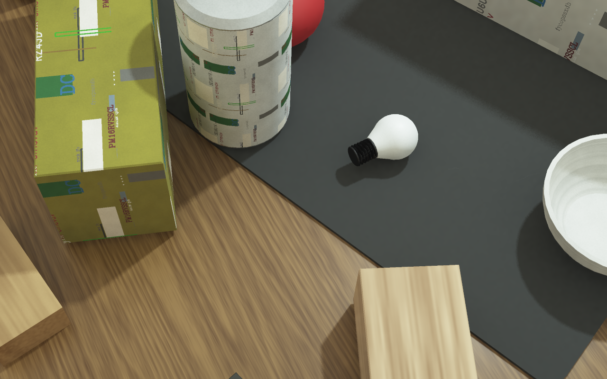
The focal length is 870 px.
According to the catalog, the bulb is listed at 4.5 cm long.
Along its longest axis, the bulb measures 4.5 cm.
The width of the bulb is 2.7 cm.
